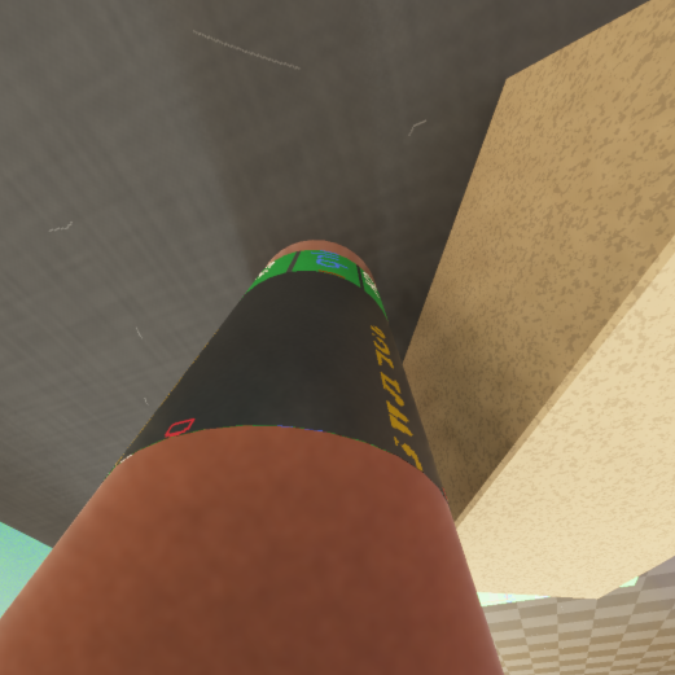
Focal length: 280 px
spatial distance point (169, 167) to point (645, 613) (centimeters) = 61.1
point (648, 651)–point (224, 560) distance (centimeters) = 76.8
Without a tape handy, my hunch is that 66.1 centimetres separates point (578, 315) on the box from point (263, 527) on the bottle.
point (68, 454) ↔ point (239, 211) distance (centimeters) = 18
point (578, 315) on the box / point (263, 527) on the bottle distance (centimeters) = 5.5
